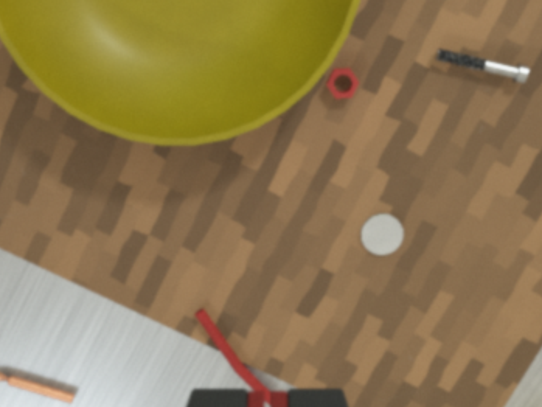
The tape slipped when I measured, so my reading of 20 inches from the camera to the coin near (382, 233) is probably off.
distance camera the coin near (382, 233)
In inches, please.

Looks like 15.7 inches.

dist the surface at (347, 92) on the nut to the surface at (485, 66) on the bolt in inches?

approx 2.5 inches

